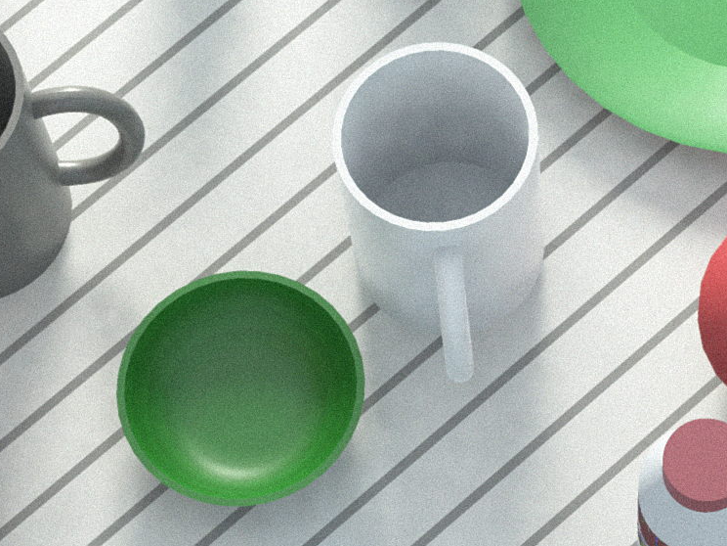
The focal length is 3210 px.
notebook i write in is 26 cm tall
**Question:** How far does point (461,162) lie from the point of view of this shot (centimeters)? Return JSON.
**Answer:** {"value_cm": 124.9}

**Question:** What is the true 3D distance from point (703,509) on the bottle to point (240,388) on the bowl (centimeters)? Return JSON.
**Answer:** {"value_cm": 20.3}

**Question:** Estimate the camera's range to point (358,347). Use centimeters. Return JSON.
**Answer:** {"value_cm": 120}

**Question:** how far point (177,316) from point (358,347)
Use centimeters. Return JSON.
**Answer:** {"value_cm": 7.2}

